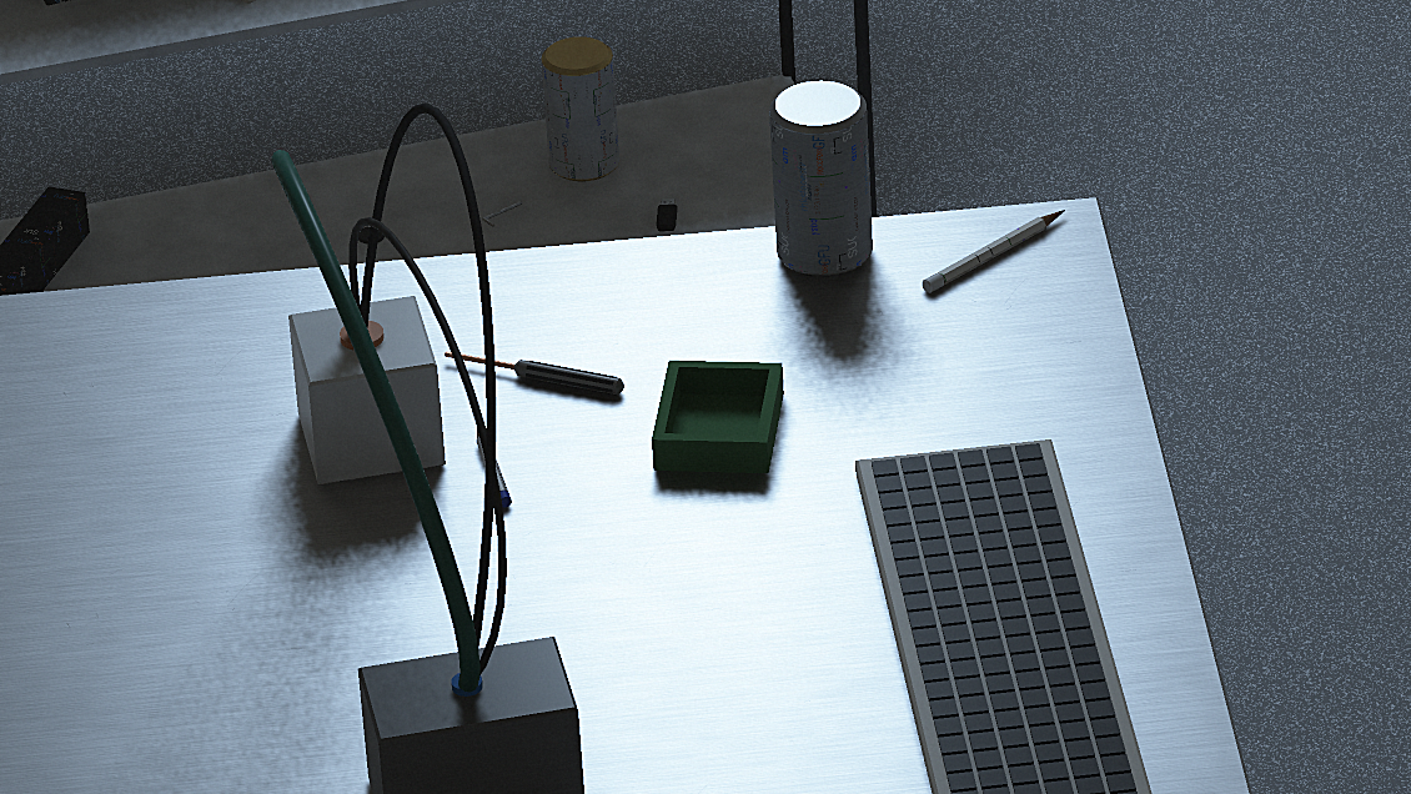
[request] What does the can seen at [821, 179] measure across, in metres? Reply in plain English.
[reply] Close to 0.07 metres.
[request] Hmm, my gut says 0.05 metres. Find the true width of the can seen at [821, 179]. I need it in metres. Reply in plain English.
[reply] 0.07 metres wide.
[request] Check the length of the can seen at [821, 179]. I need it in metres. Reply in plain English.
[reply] 0.13 metres or so.
